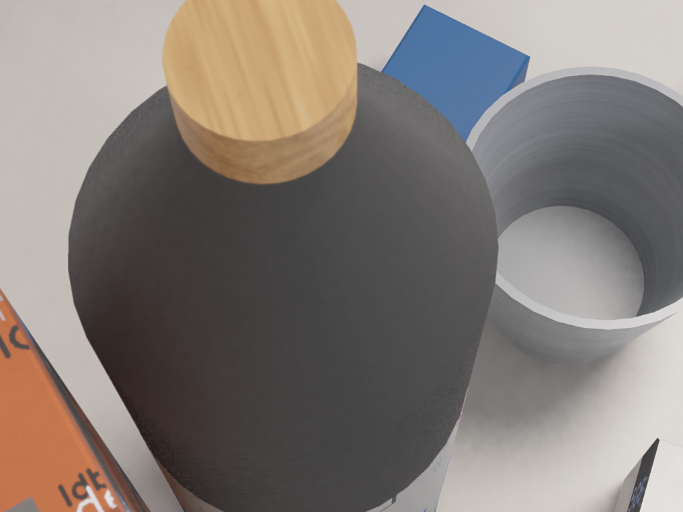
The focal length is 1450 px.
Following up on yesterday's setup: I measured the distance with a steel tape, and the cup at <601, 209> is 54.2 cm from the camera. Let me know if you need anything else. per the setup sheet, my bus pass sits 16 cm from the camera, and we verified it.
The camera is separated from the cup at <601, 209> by 54.2 cm.
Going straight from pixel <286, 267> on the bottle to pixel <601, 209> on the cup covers 31.1 cm.
